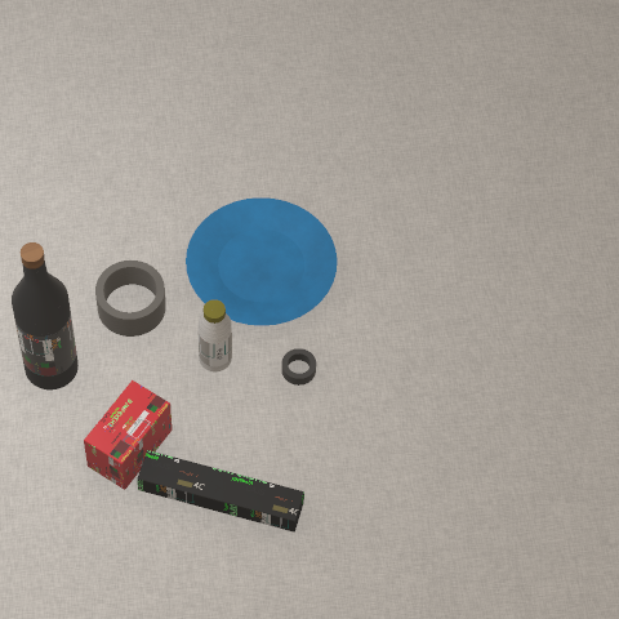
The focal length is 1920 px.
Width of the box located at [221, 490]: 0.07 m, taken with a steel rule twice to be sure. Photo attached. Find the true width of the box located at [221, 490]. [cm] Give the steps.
Real span = 7.0 cm (given)
So the width is 7.0 cm.
